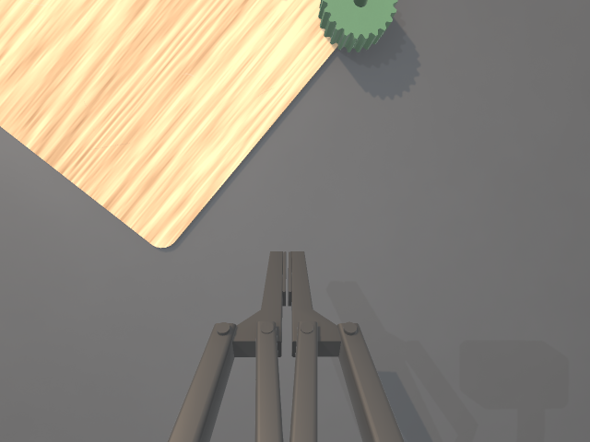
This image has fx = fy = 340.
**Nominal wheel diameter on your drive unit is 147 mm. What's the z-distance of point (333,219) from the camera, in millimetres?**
217

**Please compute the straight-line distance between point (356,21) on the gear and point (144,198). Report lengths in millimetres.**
159

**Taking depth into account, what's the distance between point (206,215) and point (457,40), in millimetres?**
192

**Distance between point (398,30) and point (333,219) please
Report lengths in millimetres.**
124

